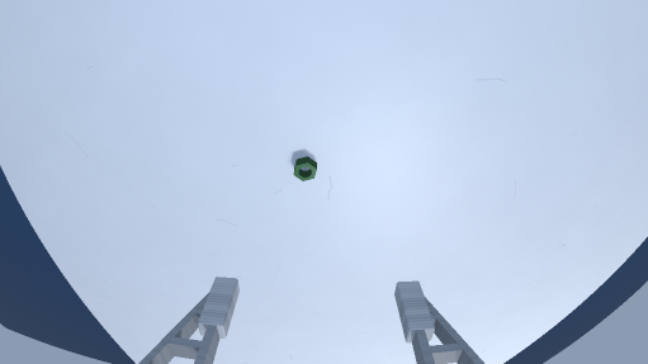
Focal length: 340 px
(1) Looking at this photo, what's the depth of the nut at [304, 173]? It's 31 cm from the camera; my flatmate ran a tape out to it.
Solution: 31 cm.
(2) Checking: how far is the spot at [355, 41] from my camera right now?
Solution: 23.4 cm.
